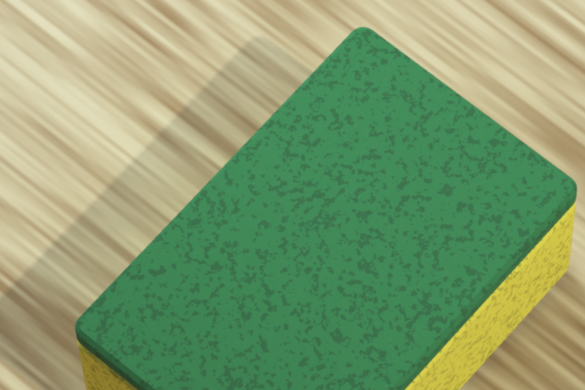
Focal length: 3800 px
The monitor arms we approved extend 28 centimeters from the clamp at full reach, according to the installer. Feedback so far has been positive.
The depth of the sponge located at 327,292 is 77.9 centimeters.
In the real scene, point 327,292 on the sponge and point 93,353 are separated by 5 centimeters, point to point.
